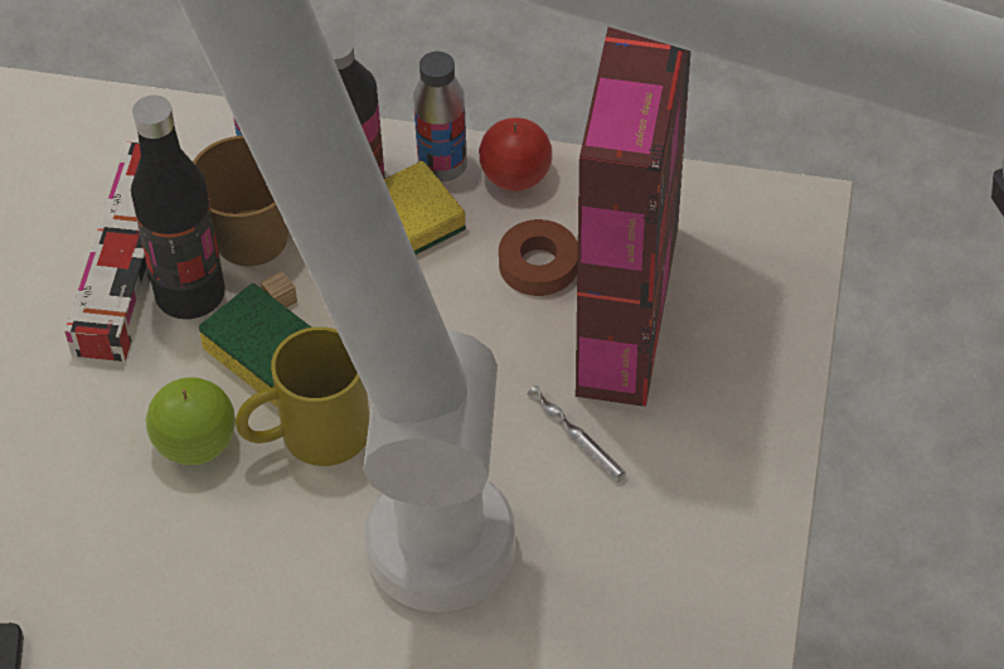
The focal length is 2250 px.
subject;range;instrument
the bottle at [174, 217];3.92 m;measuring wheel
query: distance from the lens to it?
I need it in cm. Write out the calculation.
Distance from the camera ≈ 392.0 cm (as stated)
There's nothing to calculate: the depth is 392.0 cm.
